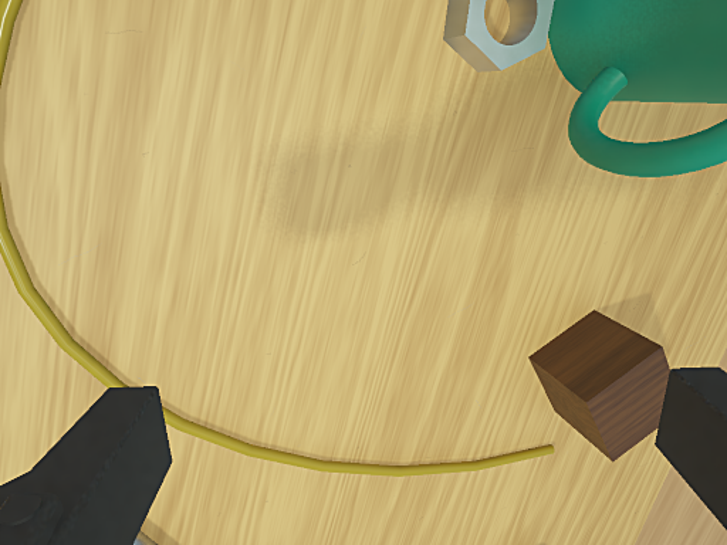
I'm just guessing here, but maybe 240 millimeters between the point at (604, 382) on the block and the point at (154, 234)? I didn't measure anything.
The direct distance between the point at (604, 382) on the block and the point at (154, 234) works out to 187 millimeters.
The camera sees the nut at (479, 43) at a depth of 174 millimeters.
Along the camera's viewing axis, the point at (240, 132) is 176 millimeters out.
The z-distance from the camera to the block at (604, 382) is 215 millimeters.
